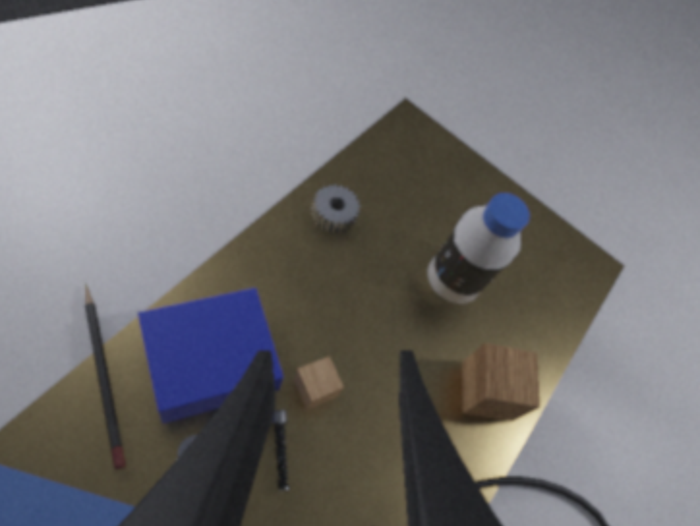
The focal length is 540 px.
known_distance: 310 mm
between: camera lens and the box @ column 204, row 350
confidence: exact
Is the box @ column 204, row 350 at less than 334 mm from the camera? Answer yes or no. yes
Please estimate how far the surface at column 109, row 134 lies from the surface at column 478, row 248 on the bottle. 275 mm
